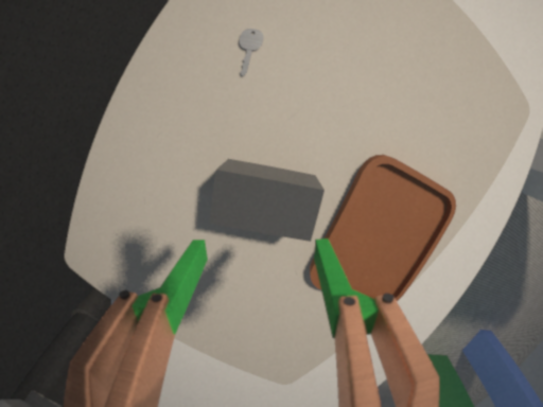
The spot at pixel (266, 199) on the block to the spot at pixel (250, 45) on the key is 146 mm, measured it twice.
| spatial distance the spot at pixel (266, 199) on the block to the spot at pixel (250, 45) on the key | 146 mm. |
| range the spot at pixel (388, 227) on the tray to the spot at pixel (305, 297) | 131 mm. |
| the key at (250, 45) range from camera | 207 mm. |
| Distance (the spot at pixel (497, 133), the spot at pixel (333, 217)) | 245 mm. |
